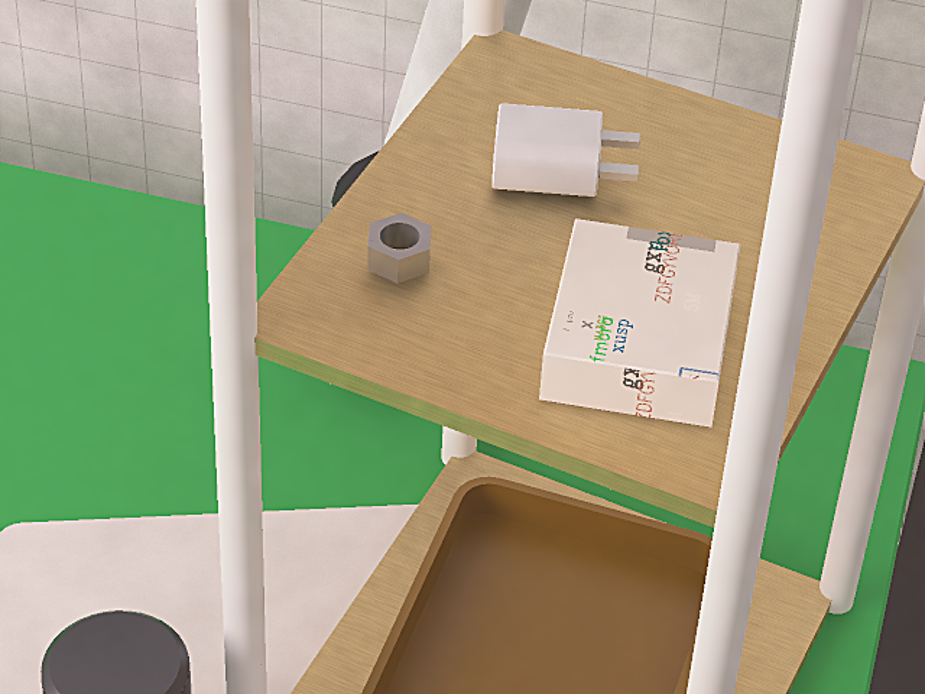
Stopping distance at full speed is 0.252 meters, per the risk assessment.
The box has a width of 0.069 meters.
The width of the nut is 0.026 meters.
